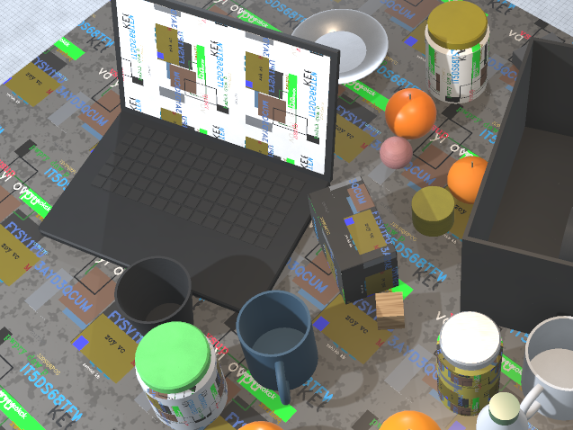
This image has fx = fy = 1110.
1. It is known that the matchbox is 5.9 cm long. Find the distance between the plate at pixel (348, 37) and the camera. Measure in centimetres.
157.7
